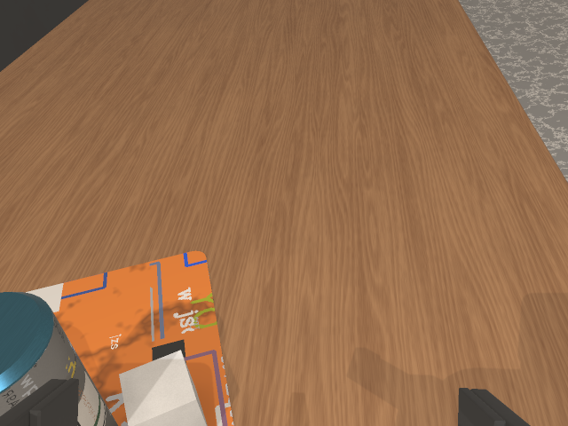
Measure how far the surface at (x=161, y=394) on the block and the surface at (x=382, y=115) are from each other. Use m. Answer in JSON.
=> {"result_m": 0.41}
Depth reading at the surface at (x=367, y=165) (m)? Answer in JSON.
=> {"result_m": 0.523}
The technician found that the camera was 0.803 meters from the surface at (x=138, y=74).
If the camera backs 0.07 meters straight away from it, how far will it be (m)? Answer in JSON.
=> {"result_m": 0.873}
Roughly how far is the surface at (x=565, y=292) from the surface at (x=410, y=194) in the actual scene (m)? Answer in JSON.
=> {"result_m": 0.154}
